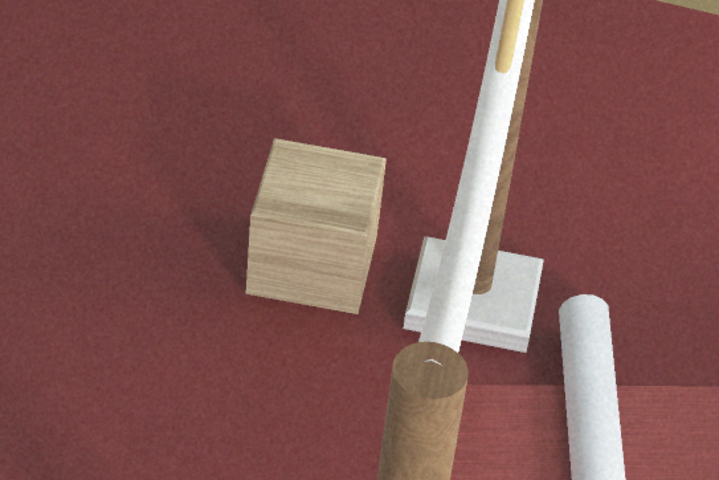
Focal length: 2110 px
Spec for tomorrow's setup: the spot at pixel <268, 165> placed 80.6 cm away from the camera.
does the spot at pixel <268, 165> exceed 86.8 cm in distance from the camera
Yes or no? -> Yes.
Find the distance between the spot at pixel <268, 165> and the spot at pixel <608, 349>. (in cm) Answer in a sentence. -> Going straight from the spot at pixel <268, 165> to the spot at pixel <608, 349> covers 18.8 cm.
